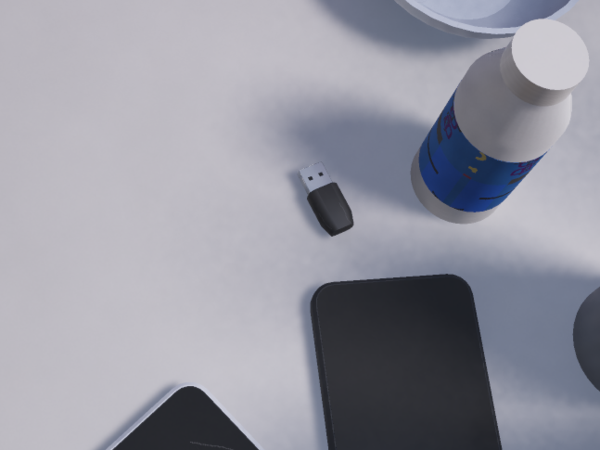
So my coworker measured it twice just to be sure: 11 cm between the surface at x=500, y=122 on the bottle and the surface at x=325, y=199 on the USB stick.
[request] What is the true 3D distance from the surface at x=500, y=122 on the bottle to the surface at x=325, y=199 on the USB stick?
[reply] 11 cm
